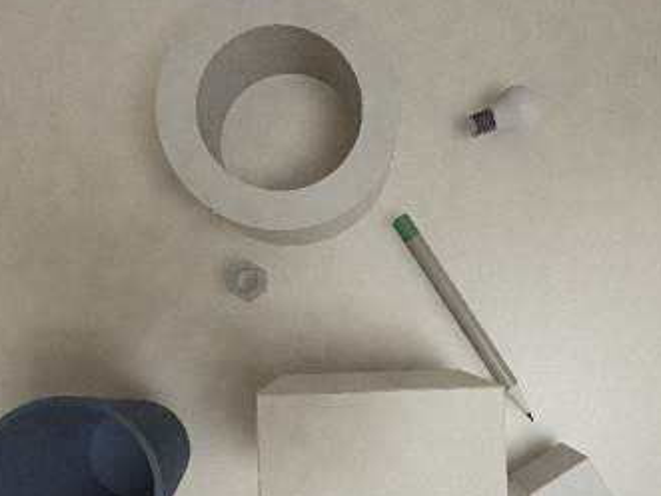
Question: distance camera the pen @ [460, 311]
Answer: Maybe 28.1 centimetres.

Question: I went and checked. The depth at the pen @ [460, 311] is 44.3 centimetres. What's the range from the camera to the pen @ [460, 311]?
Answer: Using the given value, 44.3 centimetres.

